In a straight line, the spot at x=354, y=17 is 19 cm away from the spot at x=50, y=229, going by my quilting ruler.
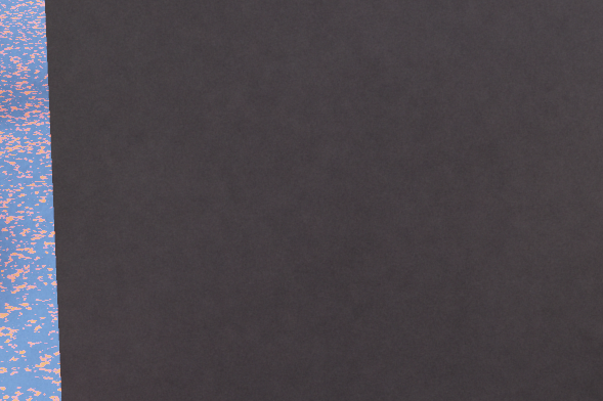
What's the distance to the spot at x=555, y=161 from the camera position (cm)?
33.8 cm

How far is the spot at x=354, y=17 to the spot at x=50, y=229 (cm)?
19 cm

